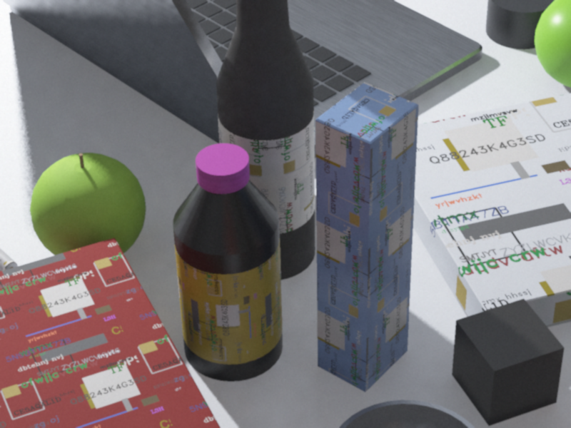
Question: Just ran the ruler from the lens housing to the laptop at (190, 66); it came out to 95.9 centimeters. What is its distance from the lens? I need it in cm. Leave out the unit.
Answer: 95.9

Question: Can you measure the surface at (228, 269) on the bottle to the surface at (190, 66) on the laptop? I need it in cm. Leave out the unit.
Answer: 19.1

